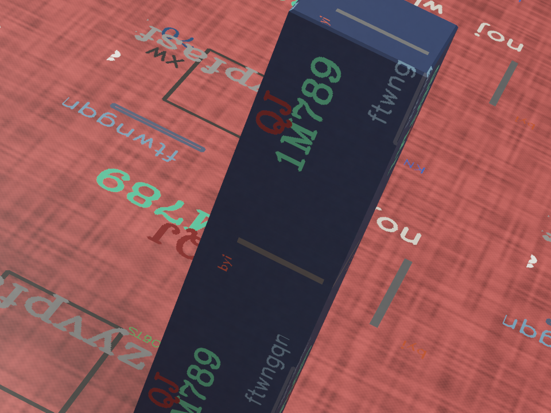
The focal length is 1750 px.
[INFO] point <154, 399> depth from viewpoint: 0.59 metres
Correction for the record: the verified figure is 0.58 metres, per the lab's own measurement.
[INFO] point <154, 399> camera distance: 0.58 metres
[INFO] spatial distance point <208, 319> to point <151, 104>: 0.24 metres
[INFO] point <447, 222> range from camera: 0.78 metres
